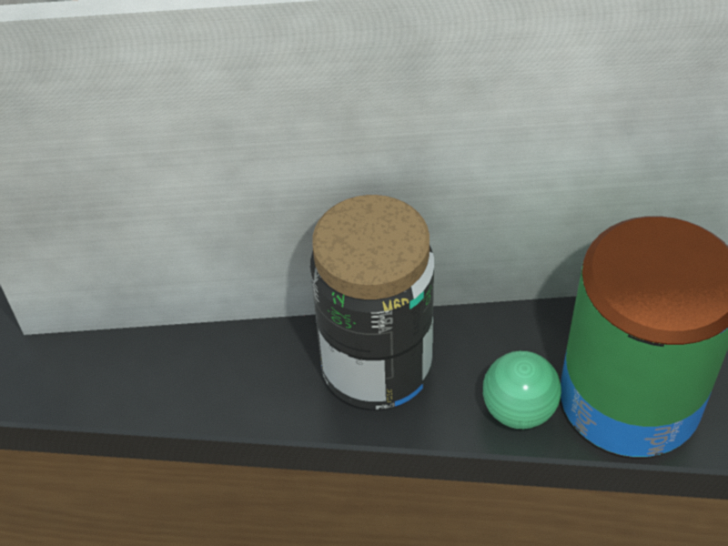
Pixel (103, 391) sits 0.62 m from the camera.
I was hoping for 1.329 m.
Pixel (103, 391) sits 0.62 m from the camera.
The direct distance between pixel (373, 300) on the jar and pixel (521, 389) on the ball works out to 0.094 m.
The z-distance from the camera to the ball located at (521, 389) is 0.569 m.
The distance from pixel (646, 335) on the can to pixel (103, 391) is 0.293 m.
